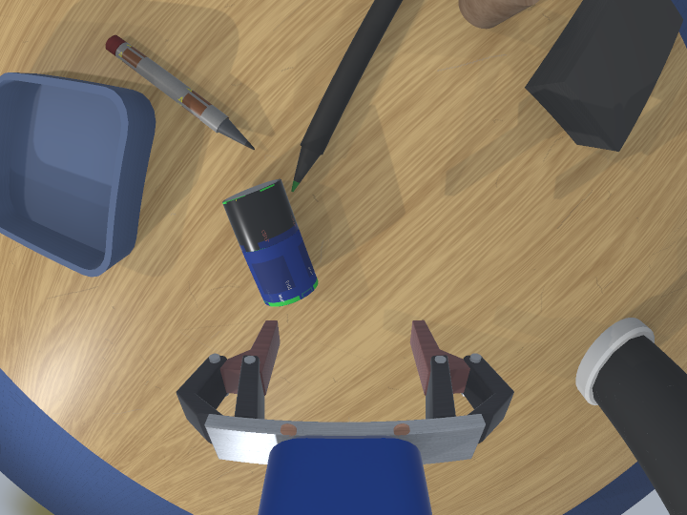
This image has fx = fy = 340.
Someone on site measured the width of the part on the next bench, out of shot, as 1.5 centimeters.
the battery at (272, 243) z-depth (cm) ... 16.4
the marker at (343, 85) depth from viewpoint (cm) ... 15.4
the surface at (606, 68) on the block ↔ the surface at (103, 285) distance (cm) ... 34.7
